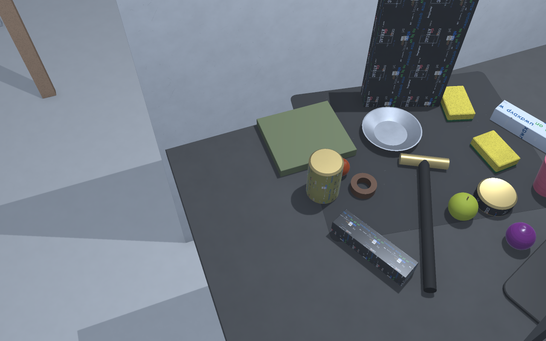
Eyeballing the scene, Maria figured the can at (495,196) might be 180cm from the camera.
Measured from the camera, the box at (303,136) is 118.5cm away.
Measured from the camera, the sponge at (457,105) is 124.2cm away.
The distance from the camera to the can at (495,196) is 106.3cm.
